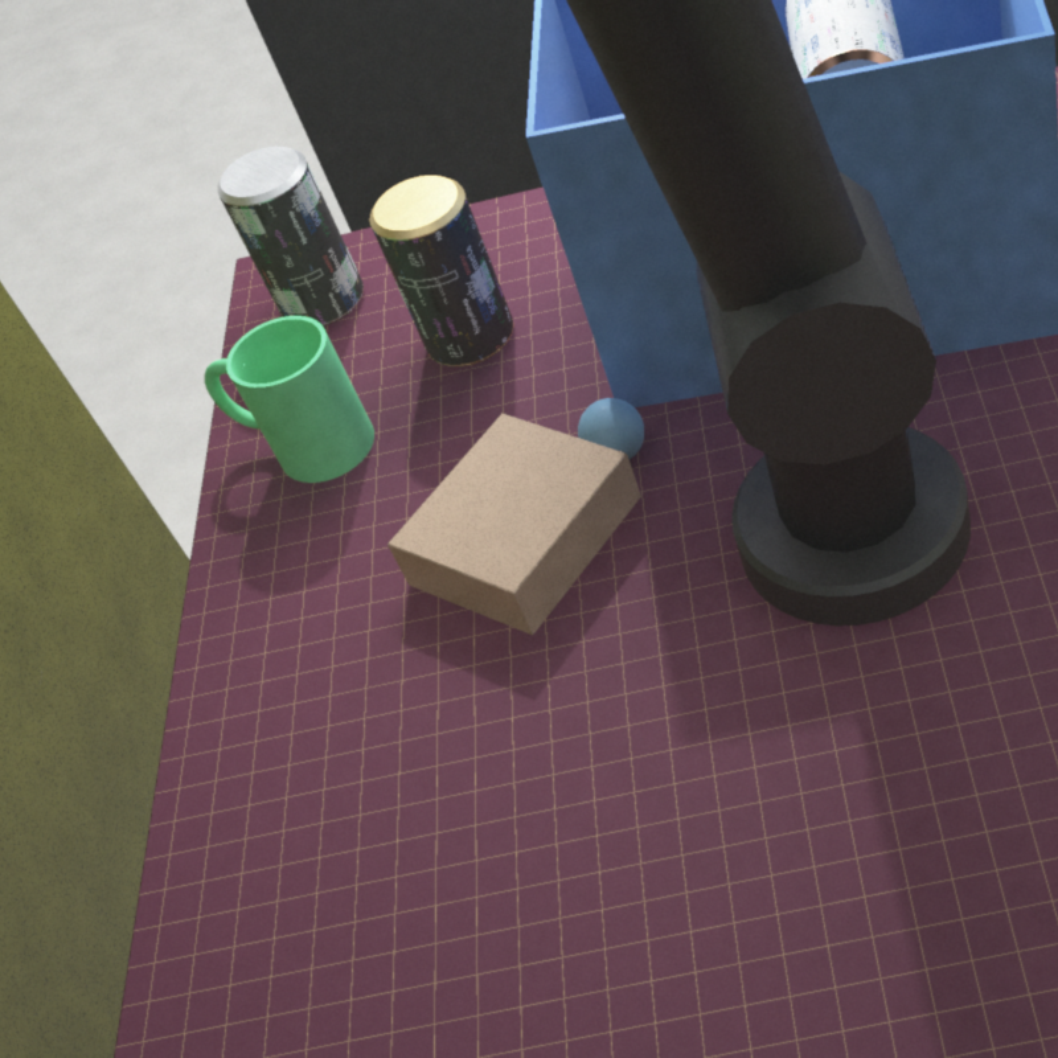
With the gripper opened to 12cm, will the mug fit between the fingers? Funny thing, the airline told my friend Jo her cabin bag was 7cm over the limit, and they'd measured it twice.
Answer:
yes
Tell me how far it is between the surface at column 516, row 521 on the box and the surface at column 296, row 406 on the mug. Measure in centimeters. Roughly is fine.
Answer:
18cm
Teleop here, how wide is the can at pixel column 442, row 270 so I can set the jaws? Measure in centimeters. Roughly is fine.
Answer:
6cm
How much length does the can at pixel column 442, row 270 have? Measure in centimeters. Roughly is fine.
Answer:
13cm
